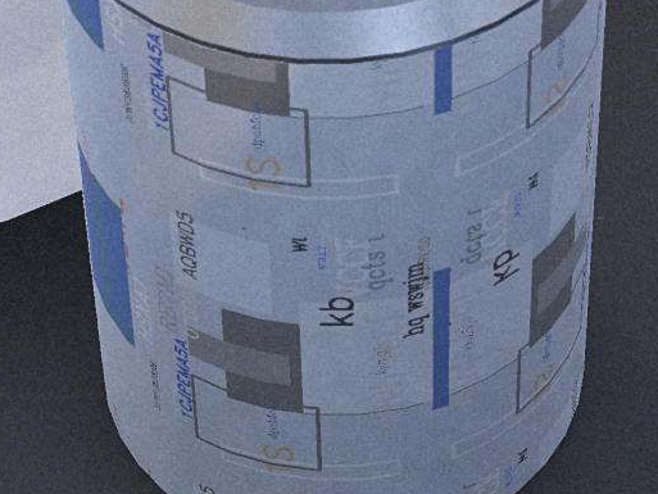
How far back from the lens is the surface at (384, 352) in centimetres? 42.7 cm
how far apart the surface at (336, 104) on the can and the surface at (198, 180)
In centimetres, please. 2.6 cm
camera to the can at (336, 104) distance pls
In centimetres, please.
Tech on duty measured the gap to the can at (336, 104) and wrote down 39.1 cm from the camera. 39.1 cm
